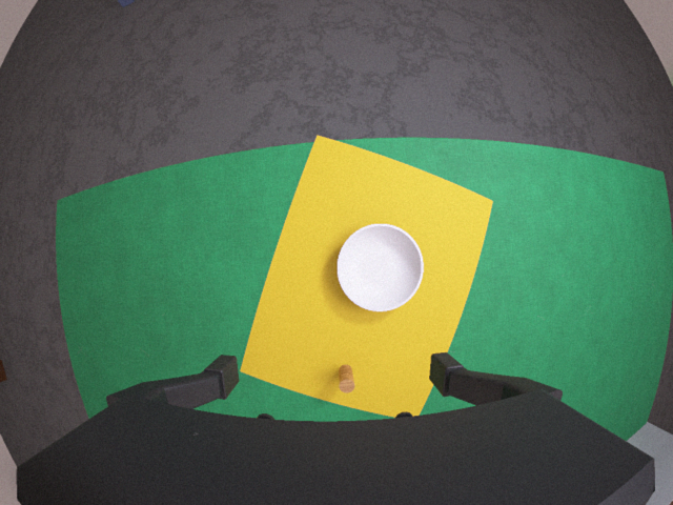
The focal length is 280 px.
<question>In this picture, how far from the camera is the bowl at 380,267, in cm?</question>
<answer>43cm</answer>
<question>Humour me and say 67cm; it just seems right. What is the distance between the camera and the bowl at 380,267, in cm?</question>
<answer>43cm</answer>
